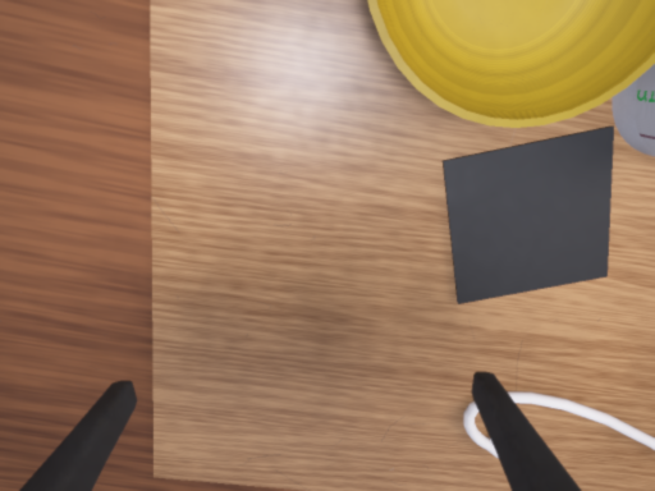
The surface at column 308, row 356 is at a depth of 24.8 cm.
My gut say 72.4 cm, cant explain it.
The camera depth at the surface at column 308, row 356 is 24.8 cm.
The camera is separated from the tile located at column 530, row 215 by 21.6 cm.
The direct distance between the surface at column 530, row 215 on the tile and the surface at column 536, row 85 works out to 6.4 cm.
